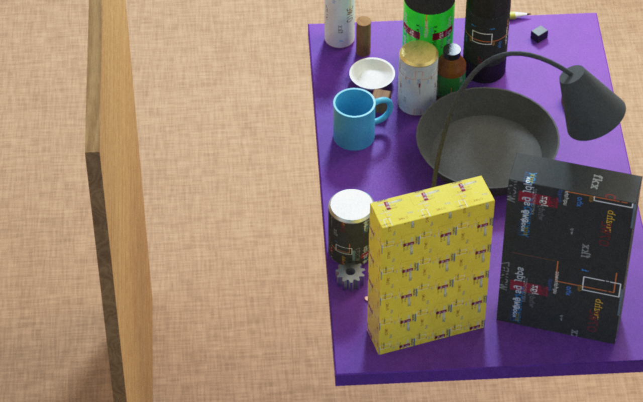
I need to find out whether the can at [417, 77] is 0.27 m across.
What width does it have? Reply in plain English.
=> The span of the can at [417, 77] from edge to edge is 0.06 m.
